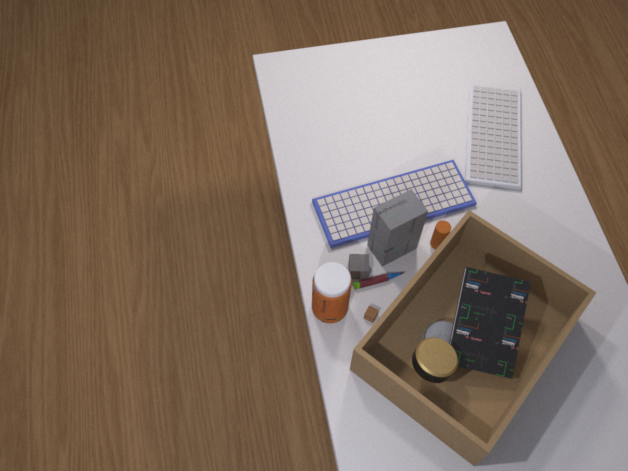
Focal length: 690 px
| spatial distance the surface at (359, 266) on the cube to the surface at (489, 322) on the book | 0.29 m |
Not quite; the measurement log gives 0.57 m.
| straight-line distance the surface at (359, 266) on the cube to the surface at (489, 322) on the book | 0.57 m |
